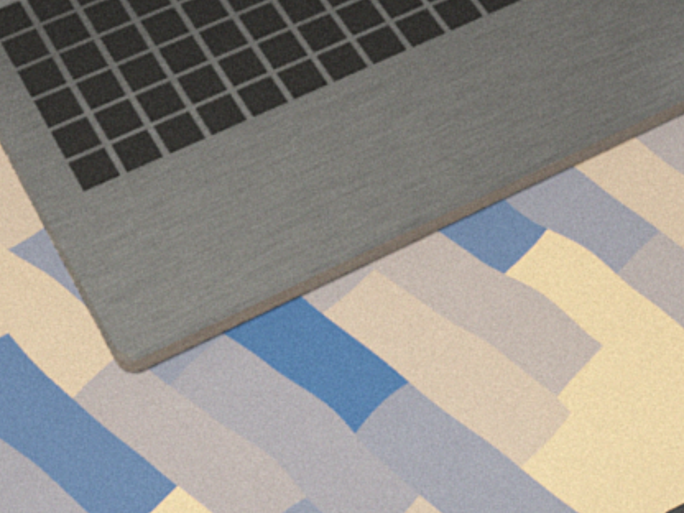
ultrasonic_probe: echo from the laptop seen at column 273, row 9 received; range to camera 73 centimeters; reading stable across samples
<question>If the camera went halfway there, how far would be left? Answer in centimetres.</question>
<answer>36.5</answer>
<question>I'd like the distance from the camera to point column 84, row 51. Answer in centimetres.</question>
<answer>72.3</answer>
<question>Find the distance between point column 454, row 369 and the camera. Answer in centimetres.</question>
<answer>62.4</answer>
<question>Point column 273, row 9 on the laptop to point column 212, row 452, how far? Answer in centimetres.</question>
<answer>23.6</answer>
